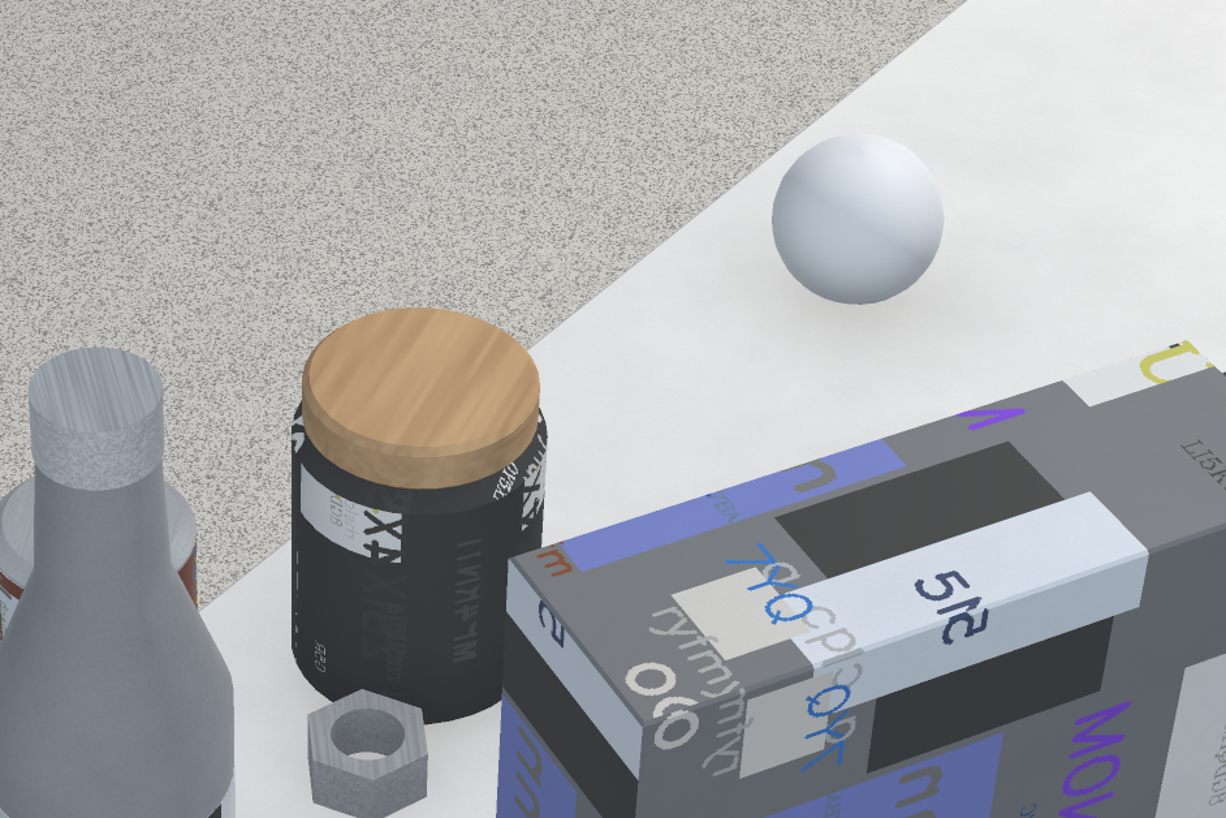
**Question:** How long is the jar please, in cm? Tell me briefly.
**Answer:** Looks like 11.3 cm.

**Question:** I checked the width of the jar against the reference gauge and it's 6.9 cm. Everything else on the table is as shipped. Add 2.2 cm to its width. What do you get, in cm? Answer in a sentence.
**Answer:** That comes to 9.1 cm.

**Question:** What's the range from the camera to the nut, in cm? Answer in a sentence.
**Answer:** The camera is 108.5 cm from the nut.

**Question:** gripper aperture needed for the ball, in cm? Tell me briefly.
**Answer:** 5.3 cm

